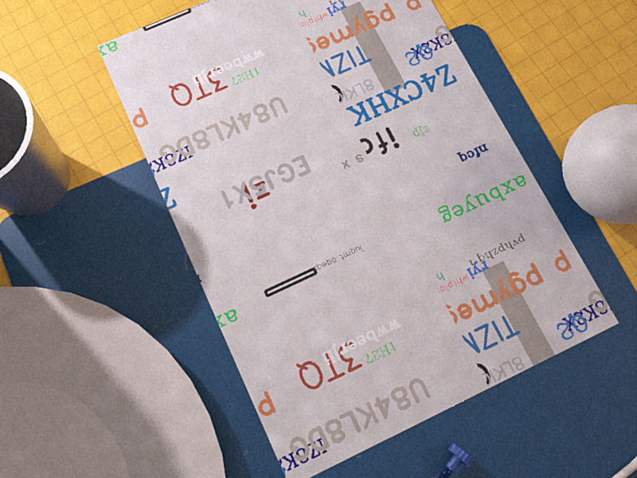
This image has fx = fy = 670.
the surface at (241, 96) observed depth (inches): 16.6
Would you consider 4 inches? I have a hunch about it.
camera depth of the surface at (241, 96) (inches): 16.6
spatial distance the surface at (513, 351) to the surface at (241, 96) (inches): 8.9
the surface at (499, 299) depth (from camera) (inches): 15.4
